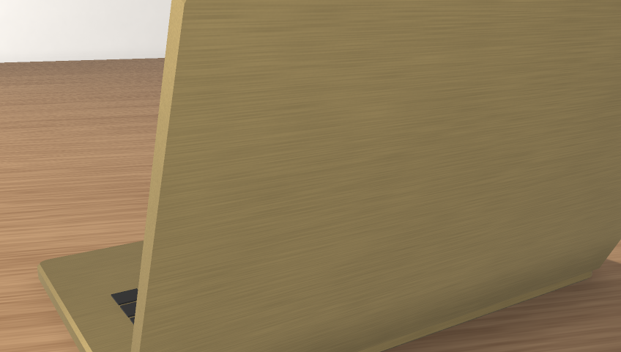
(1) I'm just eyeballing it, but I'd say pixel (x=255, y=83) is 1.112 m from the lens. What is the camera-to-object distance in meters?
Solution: Seen from the camera, pixel (x=255, y=83) lies at a depth of 0.185 m.
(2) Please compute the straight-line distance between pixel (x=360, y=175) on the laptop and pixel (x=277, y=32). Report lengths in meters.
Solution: The vector from pixel (x=360, y=175) on the laptop to pixel (x=277, y=32) has a length of 0.078 m.
